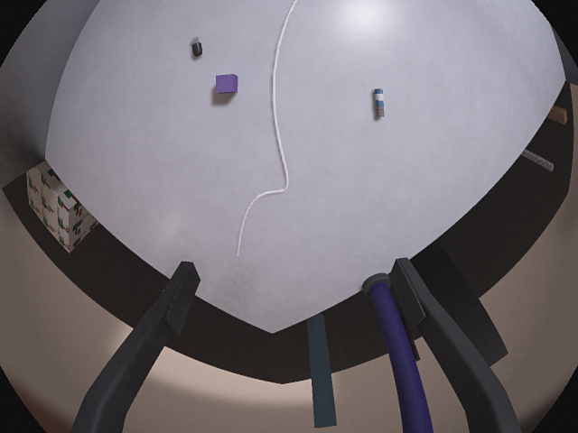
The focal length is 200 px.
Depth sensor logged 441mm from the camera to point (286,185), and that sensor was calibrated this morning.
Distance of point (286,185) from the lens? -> Based on your figure, 441mm.
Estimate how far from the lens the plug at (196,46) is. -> The depth is 264mm.
